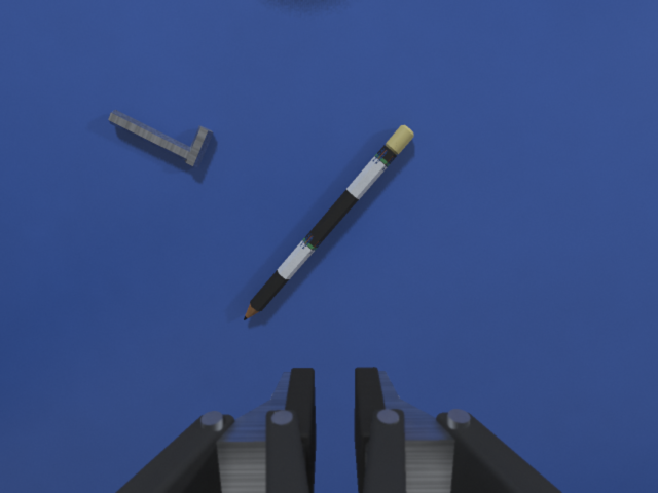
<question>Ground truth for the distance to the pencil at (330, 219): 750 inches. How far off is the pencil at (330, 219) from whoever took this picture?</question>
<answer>Roughly 8.1 inches. The 750 inches figure must have the wrong number or unit.</answer>
